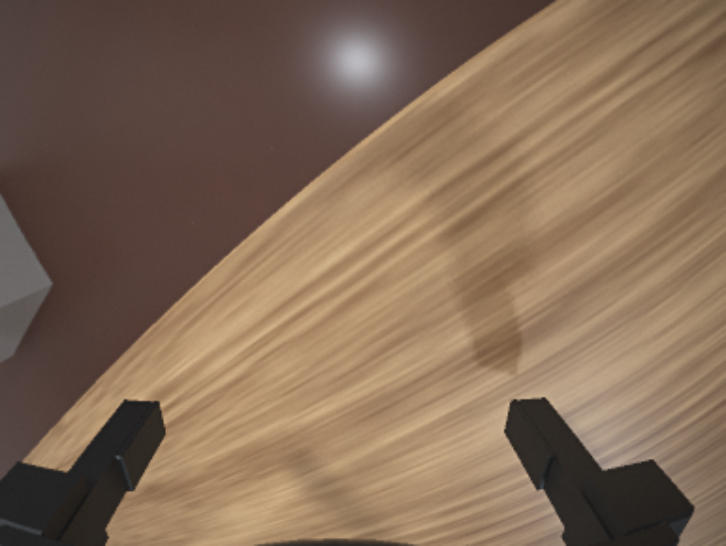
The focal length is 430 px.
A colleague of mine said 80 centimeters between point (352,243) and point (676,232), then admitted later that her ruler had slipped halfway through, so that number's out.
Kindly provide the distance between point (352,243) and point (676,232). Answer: 10 centimeters
